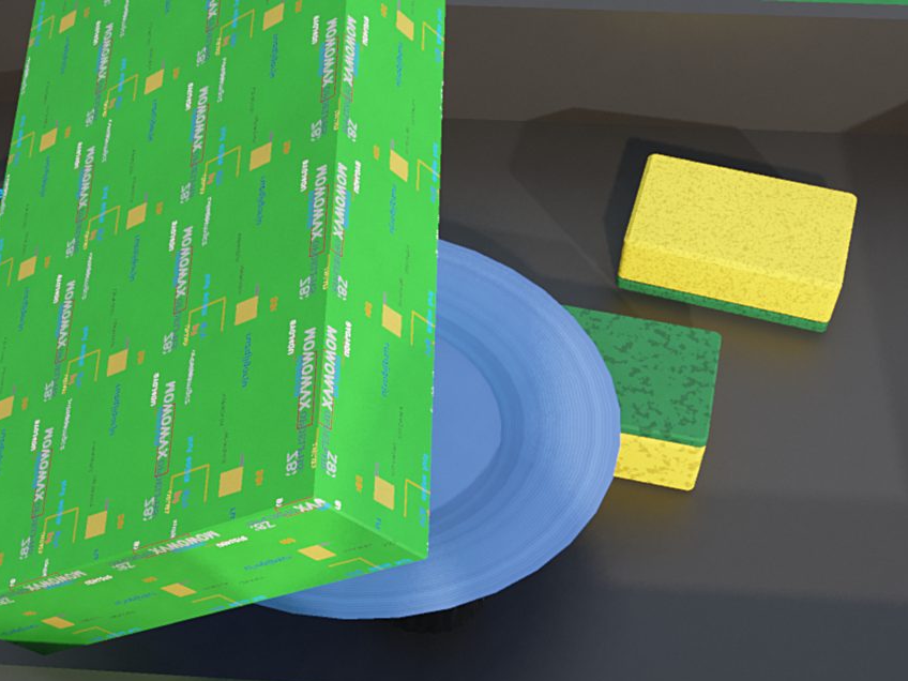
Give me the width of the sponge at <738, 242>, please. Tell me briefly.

Roughly 6.8 centimetres.

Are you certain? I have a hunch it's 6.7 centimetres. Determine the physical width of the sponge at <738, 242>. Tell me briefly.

About 6.8 centimetres across.

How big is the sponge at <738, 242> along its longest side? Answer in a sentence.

That's around 9.7 centimetres.

